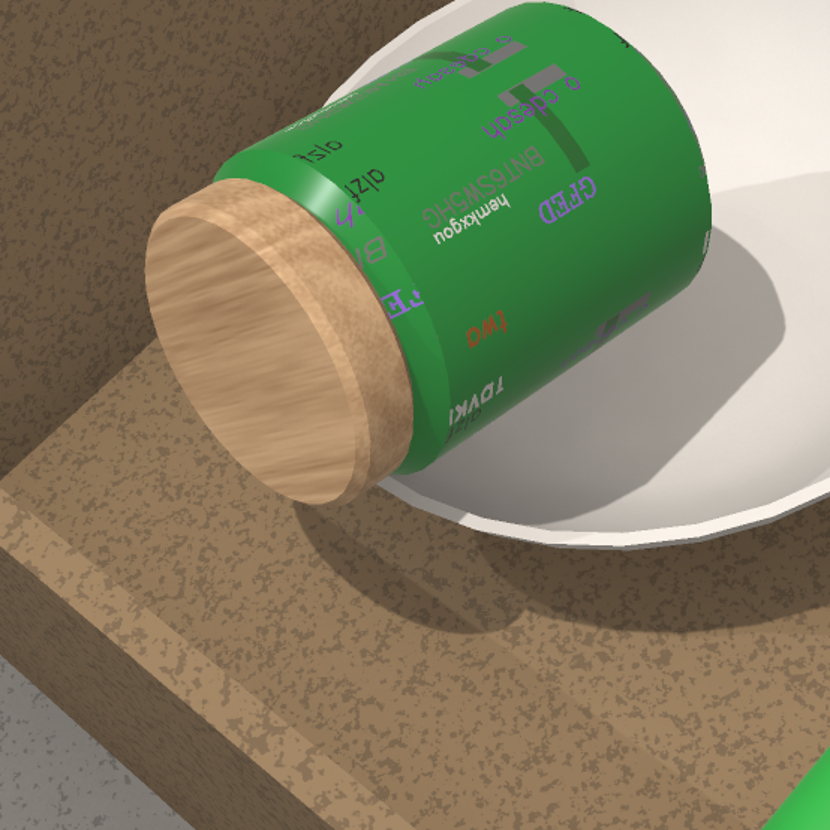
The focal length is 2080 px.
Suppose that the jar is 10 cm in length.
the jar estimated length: 10 cm
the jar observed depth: 33.2 cm
